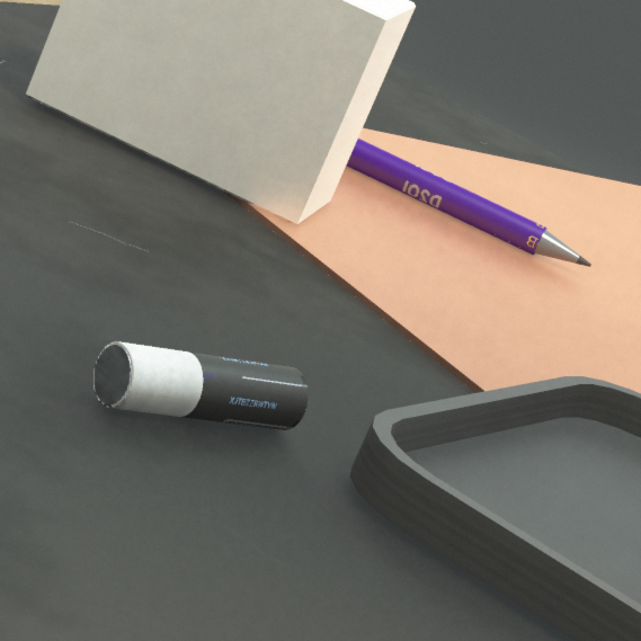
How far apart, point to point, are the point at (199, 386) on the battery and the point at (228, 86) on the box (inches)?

around 7.8 inches

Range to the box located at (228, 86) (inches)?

around 29.7 inches

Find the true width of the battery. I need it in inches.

around 0.5 inches

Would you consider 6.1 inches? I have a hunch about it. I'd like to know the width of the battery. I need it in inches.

around 0.5 inches

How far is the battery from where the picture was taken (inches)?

around 22.8 inches

